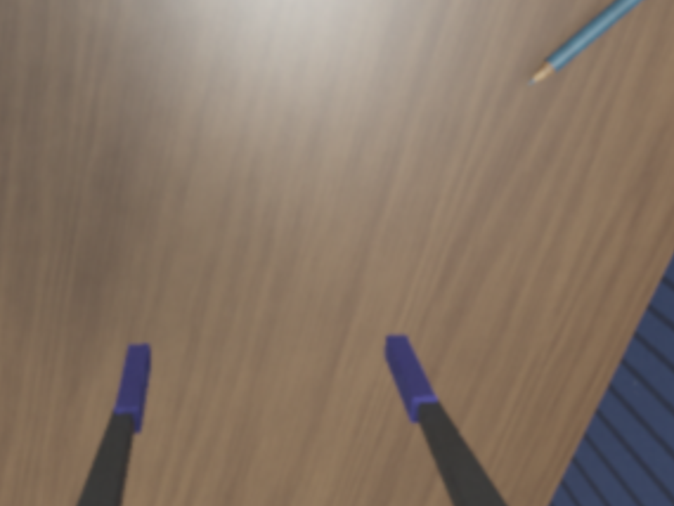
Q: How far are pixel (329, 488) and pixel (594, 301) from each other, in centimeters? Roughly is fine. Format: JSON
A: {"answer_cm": 16}
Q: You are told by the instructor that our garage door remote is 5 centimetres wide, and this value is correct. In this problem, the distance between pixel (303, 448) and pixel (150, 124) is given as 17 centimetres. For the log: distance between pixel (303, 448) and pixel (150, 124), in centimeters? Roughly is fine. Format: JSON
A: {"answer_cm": 17}
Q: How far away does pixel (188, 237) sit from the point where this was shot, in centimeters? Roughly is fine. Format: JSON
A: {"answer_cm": 28}
